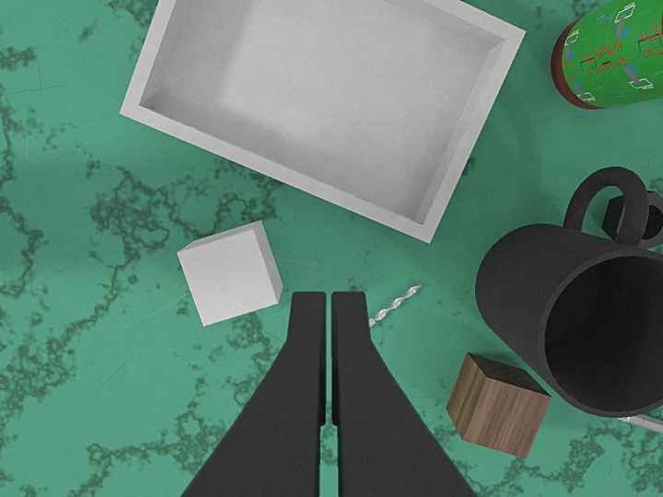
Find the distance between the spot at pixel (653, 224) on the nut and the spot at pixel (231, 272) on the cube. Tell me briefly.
Close to 9.9 inches.
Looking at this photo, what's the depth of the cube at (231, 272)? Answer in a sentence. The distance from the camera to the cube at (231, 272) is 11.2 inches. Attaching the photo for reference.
You said it's 11.2 inches.
